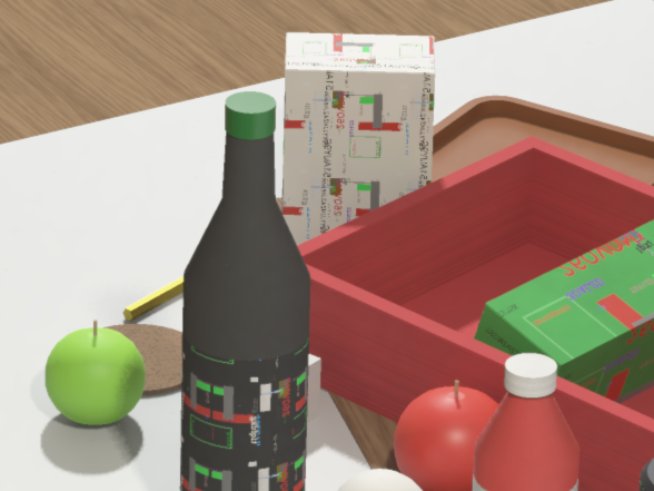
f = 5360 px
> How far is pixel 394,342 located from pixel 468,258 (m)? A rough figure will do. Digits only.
0.2
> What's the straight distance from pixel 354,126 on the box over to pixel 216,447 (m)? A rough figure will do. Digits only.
0.4
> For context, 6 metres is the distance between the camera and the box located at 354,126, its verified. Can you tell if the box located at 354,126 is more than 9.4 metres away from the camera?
Nope
